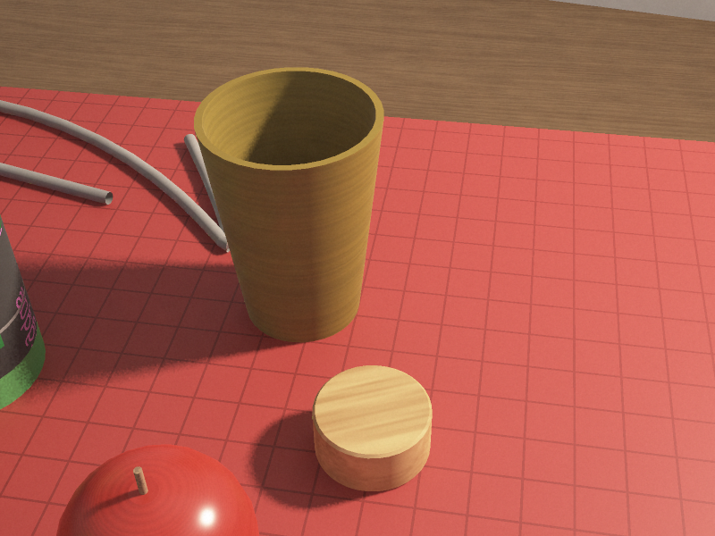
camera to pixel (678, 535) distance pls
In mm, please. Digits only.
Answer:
324
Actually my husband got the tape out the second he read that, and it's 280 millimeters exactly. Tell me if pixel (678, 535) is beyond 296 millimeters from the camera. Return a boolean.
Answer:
False
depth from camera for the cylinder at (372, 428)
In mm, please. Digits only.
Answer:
289
